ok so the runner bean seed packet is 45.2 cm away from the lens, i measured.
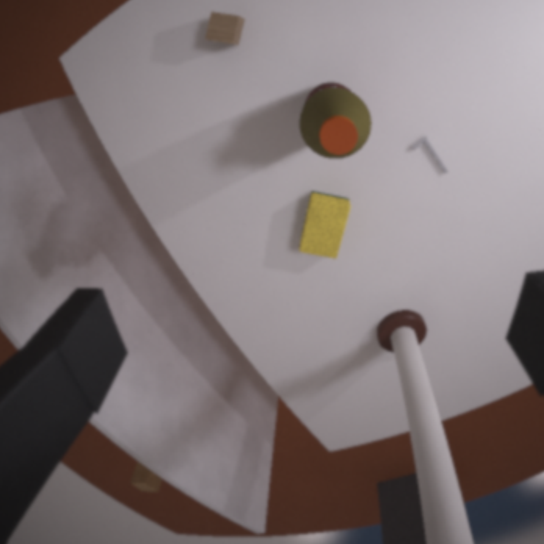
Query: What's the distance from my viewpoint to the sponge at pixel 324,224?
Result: ~48.7 cm
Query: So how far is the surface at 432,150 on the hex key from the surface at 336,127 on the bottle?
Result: ~24.5 cm
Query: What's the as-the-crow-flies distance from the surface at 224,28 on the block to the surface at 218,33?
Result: ~1 cm
